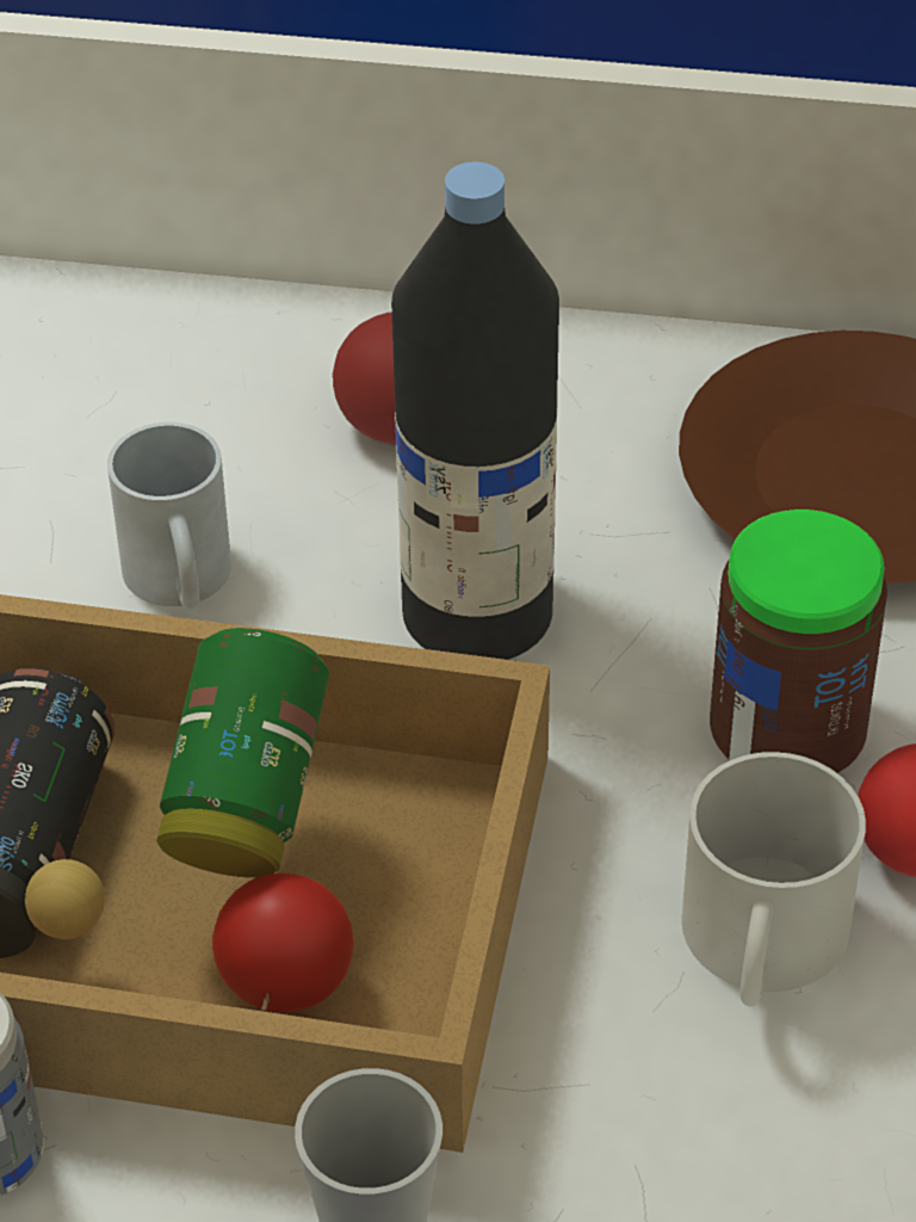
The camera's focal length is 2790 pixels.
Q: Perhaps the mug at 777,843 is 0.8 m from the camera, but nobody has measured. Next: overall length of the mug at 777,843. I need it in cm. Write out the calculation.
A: Distance from the camera ≈ 143.1 cm
Endpoints: (763, 990), (783, 753)
Apparent size = sqrt((783 - 763)^2 + (990 - 753)^2) = 238 px
Physical size = distance from the camera * apparent size / focal length = 143.1 * 238 / 2790 = 12.2 cm
